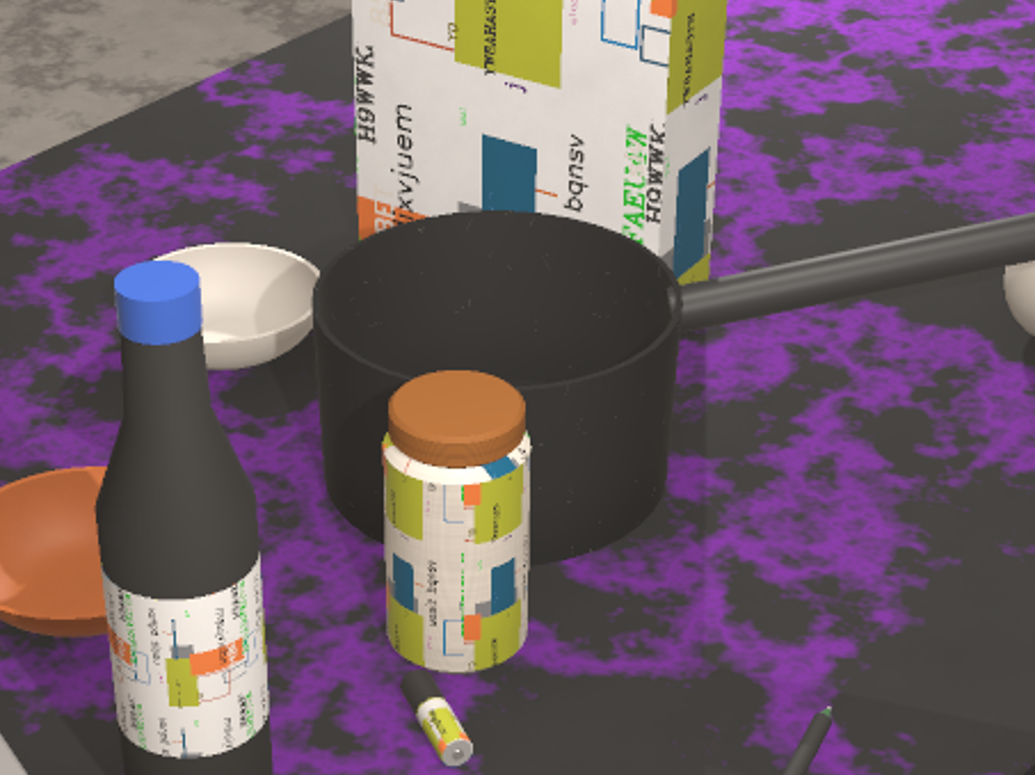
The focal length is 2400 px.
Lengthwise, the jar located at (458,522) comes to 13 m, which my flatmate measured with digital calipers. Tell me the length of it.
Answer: Roughly 12.8 centimeters. The 13 m figure must have the wrong number or unit.
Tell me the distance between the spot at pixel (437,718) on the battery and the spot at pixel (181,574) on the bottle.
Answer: 15.6 centimeters
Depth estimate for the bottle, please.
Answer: 87.7 centimeters
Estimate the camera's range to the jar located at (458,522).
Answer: 97.8 centimeters
